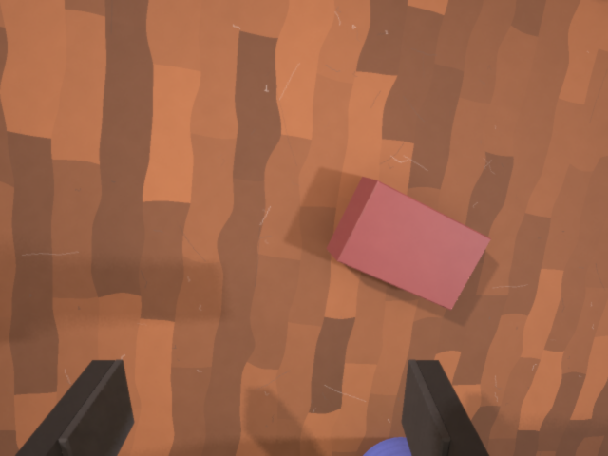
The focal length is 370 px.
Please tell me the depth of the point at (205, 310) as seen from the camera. 15.6 centimetres or so.
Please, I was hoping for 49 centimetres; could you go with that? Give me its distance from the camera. Its depth is about 15.6 centimetres.
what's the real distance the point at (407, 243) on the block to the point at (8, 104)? Just about 15.1 centimetres.
